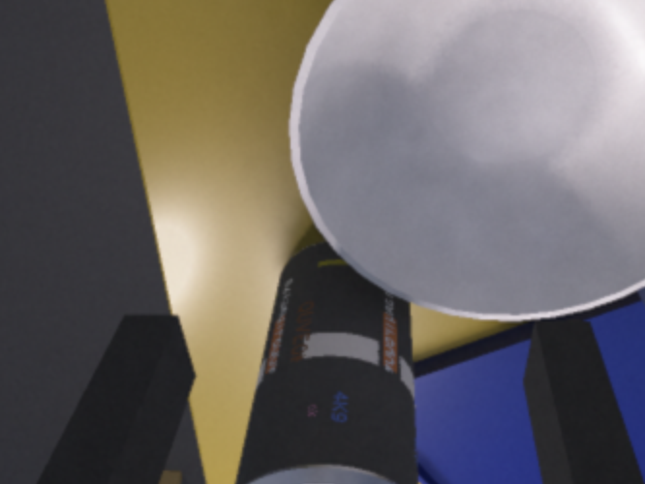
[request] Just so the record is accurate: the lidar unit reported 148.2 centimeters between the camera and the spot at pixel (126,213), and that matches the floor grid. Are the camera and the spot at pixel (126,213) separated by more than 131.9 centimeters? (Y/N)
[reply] Y.
